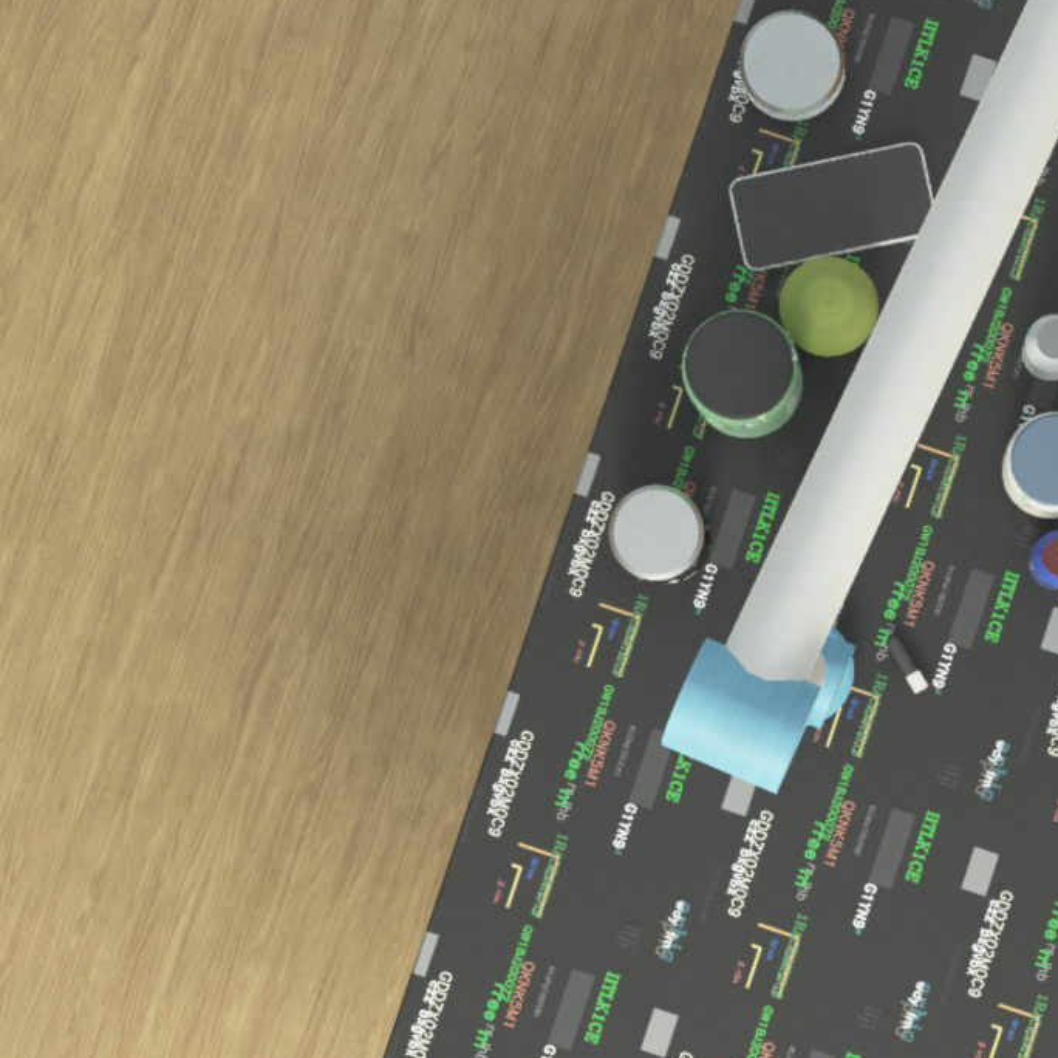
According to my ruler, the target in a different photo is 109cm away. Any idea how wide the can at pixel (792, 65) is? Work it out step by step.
Depth ≈ 277.4 cm
Endpoints: (740, 65), (843, 65)
Apparent span = 843 − 740 = 103 px
Focal length ≈ 3460 px
Real span = depth × apparent span / focal length = 277.4 × 103 / 3460 = 8.3 cm
